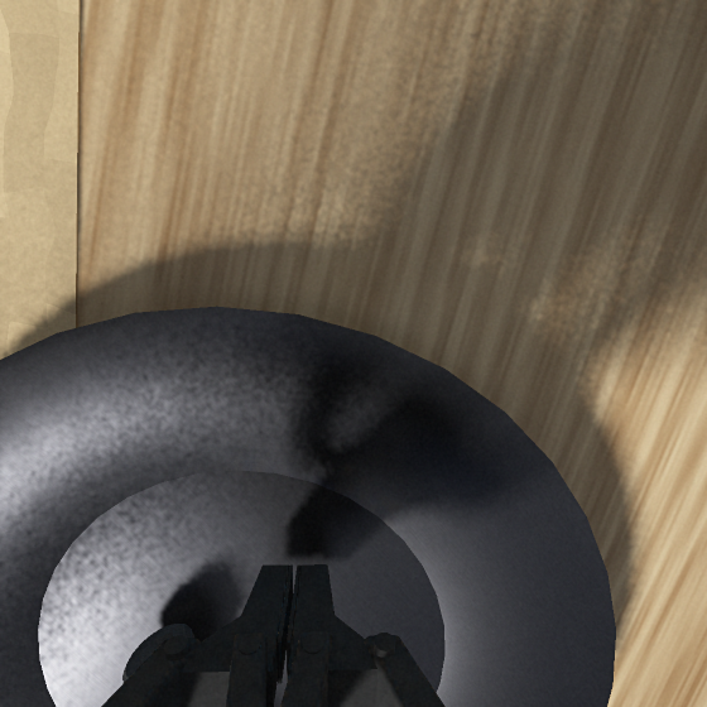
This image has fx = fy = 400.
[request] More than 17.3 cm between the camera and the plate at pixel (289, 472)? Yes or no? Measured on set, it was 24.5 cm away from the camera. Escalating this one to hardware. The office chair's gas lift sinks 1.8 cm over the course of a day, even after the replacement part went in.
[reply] yes
